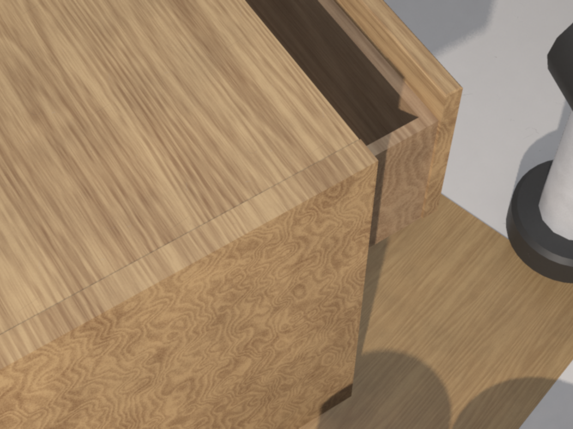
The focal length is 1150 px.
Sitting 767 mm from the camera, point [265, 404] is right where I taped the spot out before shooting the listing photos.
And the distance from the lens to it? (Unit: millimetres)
767 mm
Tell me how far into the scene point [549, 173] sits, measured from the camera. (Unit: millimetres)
Around 874 mm
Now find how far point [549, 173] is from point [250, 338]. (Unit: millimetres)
Around 320 mm
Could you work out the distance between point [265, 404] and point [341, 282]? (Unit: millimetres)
Around 130 mm
